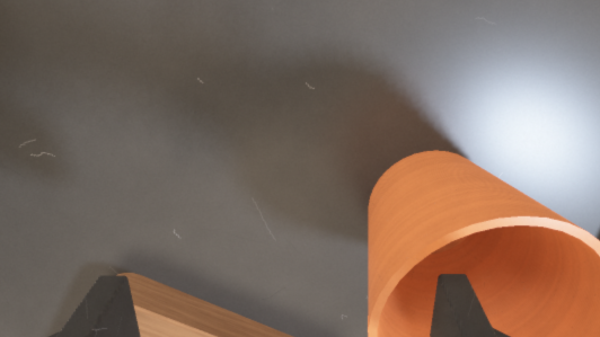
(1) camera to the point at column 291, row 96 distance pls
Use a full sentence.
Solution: The camera is 18.5 cm from the point at column 291, row 96.
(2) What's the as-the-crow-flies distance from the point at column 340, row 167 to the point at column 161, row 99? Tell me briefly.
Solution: About 8.2 cm apart.
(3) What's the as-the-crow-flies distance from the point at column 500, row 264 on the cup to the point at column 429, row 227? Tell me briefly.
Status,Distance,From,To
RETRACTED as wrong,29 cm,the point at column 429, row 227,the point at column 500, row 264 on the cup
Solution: I get 7.9 cm.
